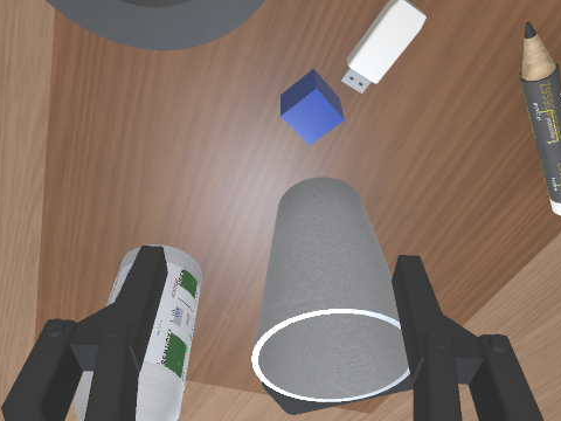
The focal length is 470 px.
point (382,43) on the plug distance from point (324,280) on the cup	4.7 inches
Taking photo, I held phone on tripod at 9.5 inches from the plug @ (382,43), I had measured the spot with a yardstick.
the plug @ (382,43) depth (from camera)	9.5 inches
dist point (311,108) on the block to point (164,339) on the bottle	6.6 inches
